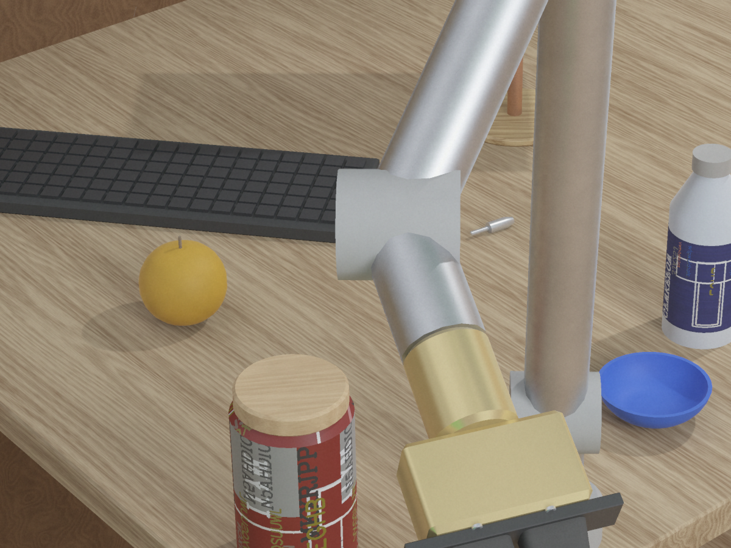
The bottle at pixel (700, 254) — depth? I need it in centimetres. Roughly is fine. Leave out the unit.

160

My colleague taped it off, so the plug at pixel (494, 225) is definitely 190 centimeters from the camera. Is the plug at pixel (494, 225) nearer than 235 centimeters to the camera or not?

yes

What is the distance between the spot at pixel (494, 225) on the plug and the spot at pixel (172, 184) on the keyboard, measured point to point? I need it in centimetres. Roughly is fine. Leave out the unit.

30

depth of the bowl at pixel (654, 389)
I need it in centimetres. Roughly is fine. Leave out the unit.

169

